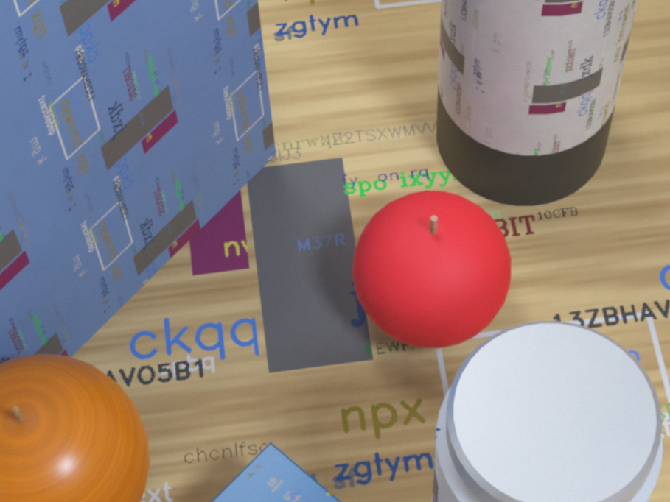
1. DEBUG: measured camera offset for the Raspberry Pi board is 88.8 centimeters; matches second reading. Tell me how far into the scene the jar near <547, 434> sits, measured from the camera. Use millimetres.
Roughly 472 millimeters
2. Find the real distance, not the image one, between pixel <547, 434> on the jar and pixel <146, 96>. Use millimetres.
Roughly 201 millimeters
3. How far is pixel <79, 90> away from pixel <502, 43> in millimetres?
Roughly 159 millimeters
